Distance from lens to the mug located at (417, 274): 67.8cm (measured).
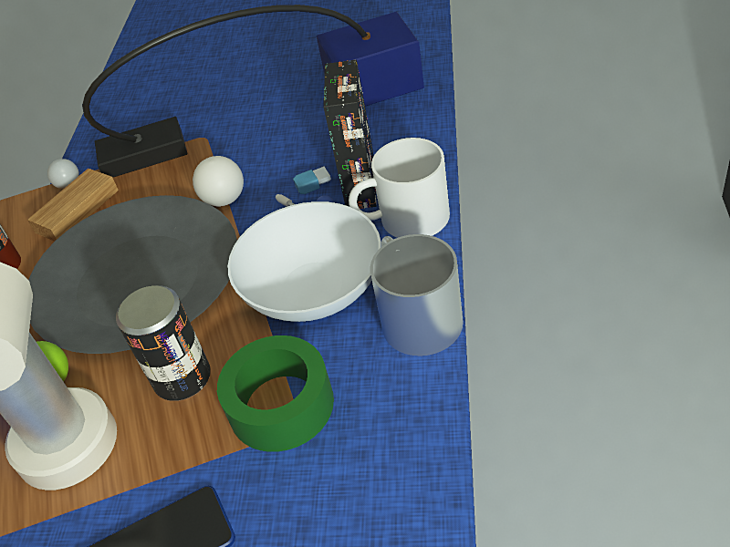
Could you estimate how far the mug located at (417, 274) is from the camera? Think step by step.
Depth = 67.8 cm (from the question)
No estimate is needed, so the answer is 67.8 cm.
